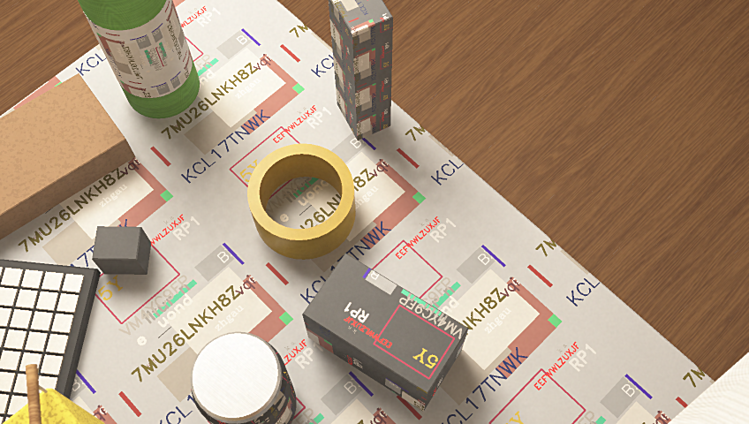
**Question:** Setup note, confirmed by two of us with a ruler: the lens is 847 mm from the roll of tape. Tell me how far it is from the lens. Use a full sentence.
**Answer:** The distance between the lens and the roll of tape is 847 mm.

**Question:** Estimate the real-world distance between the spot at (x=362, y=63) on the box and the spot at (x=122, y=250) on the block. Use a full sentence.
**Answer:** A string stretched from the spot at (x=362, y=63) on the box to the spot at (x=122, y=250) on the block would measure 272 mm.

